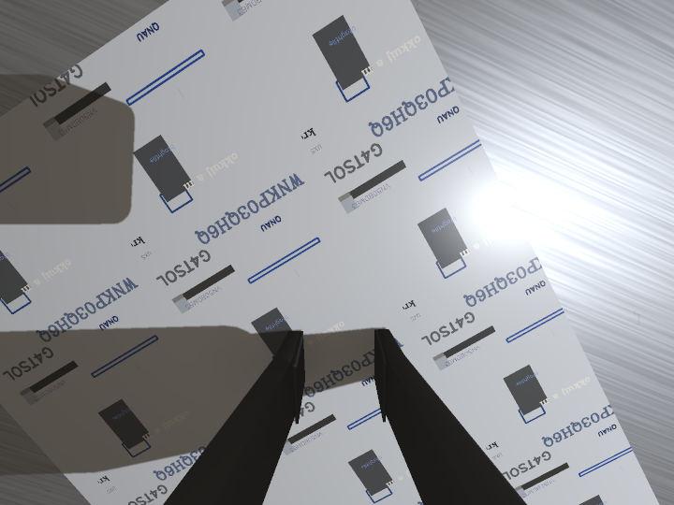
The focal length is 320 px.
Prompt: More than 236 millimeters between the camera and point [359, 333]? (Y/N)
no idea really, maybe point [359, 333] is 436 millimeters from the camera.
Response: N

